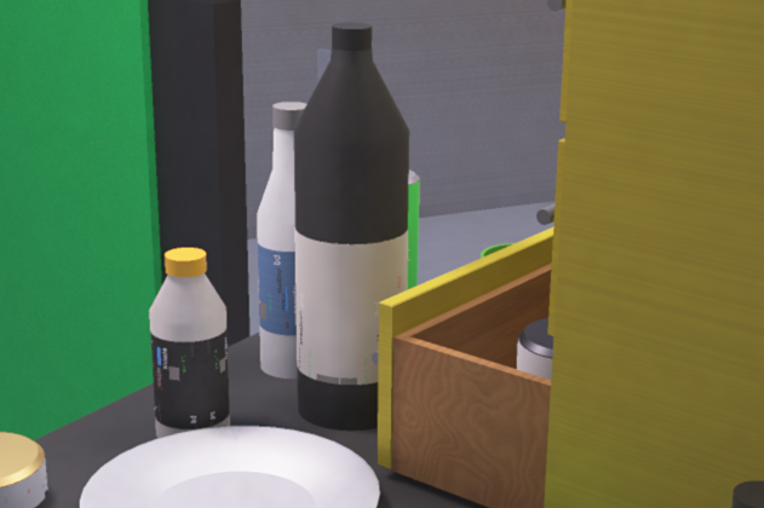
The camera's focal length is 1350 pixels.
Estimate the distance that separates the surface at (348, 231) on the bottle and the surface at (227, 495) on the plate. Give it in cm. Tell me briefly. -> roughly 21.3 centimeters
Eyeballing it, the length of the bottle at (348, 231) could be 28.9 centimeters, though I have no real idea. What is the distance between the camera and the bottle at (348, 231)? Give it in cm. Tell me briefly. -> 100.6 centimeters.
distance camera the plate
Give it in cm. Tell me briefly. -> It's about 95.4 centimeters away.
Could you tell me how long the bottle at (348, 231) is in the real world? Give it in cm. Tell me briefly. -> That's around 31.5 centimeters.
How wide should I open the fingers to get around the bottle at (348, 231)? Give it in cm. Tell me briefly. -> It's about 8.5 centimeters across.
